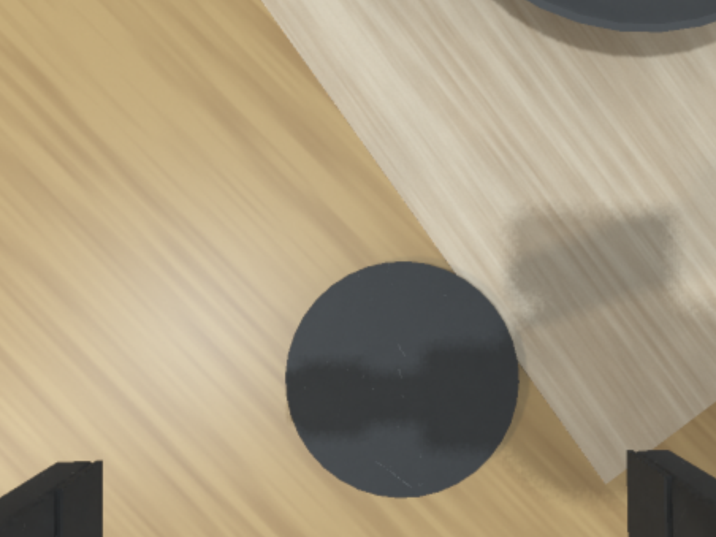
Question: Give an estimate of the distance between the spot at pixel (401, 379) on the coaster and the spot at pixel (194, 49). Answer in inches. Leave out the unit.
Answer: 6

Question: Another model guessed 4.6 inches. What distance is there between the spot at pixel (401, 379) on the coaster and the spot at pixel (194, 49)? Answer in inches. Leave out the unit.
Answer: 6

